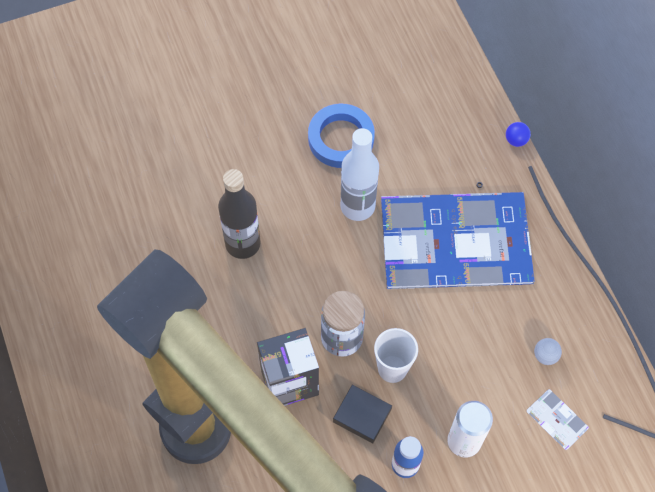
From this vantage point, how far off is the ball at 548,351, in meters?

1.78 metres.

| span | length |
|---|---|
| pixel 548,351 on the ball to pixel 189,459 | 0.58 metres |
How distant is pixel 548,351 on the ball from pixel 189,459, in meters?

0.58 metres.

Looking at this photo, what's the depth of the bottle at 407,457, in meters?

1.64 metres.

